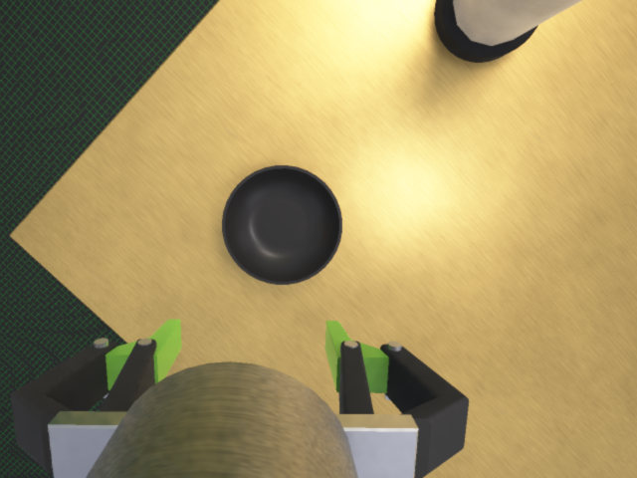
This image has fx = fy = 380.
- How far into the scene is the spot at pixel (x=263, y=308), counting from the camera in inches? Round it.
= 16
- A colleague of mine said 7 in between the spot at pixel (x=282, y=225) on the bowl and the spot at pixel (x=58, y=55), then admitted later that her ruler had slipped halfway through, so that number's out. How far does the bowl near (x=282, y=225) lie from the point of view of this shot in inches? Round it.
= 15
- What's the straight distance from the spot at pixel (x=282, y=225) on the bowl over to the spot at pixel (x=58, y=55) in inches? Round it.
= 50
